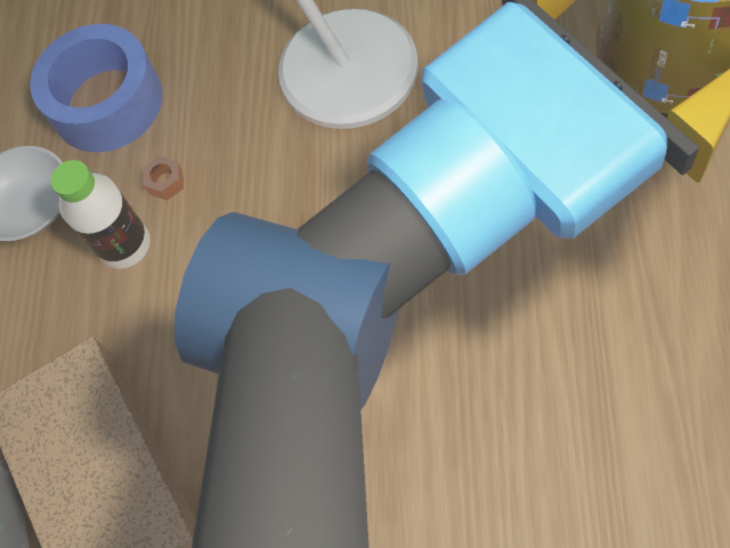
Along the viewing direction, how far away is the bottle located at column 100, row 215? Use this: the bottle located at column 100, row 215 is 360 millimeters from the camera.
360 millimeters

